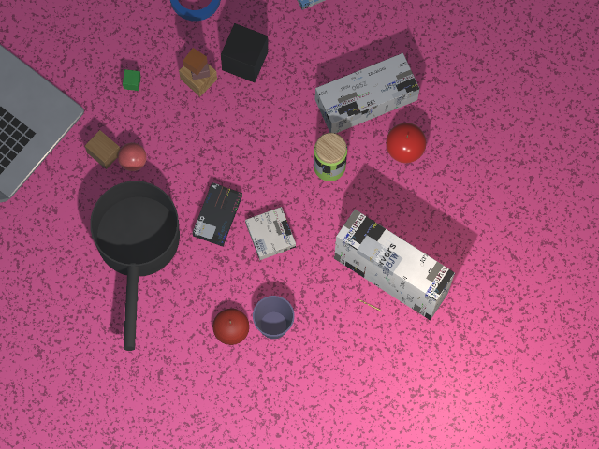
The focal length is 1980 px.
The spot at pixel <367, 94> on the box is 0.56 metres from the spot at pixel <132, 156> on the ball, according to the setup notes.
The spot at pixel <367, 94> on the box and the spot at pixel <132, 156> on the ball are 0.56 metres apart.
